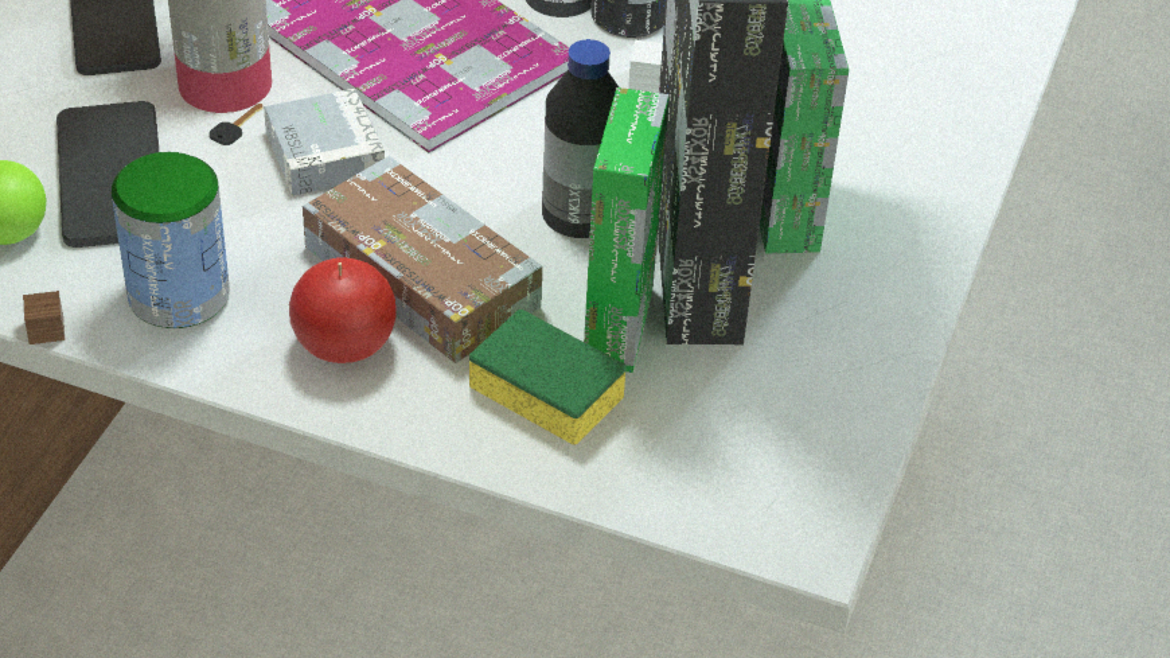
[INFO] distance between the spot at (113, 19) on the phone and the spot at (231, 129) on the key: 0.17 m
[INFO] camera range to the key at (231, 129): 1.71 m
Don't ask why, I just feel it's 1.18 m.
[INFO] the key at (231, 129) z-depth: 1.71 m
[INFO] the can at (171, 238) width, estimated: 0.07 m
